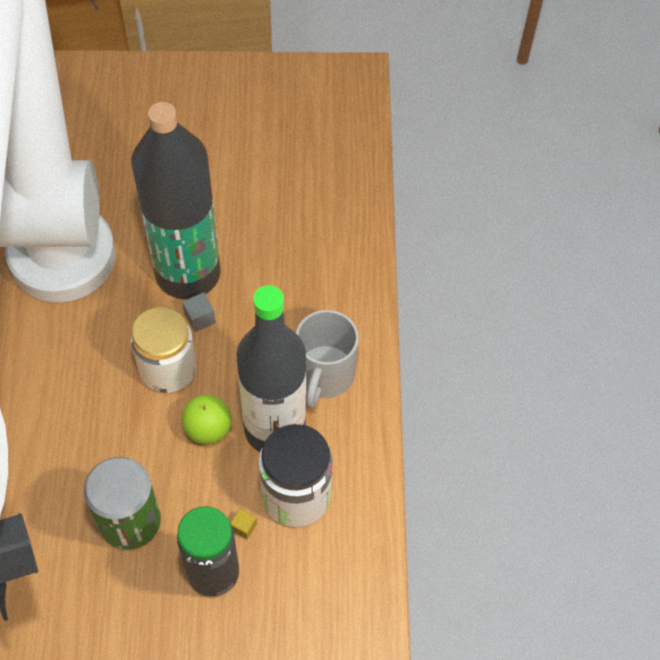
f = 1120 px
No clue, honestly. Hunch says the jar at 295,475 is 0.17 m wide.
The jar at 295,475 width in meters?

0.08 m, roughly.

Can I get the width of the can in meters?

0.07 m wide.

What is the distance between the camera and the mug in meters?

Roughly 1.43 m from the viewpoint.

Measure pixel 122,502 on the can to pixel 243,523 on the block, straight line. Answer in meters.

About 0.16 m.

